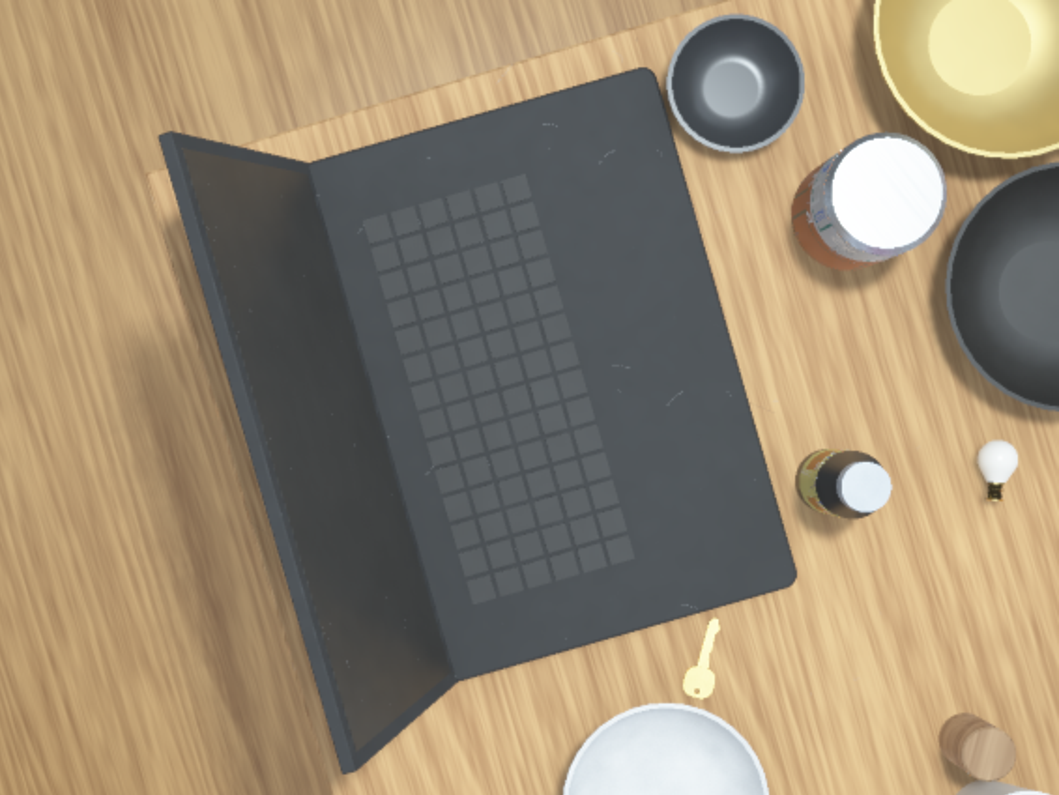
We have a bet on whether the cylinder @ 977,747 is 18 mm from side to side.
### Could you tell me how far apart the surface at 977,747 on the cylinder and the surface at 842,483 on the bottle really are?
204 mm.

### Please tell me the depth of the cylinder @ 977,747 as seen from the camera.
1076 mm.

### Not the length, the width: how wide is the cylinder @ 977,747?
33 mm.

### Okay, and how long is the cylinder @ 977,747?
54 mm.

